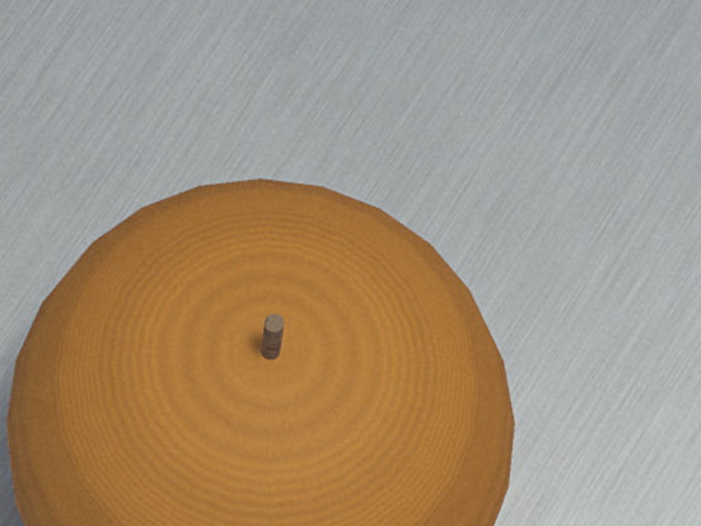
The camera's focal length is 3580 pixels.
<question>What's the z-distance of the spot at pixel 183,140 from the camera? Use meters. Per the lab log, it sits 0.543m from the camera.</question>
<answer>0.543m</answer>
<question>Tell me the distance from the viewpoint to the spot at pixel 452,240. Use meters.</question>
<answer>0.54m</answer>
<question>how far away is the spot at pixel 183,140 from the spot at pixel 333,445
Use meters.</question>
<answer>0.095m</answer>
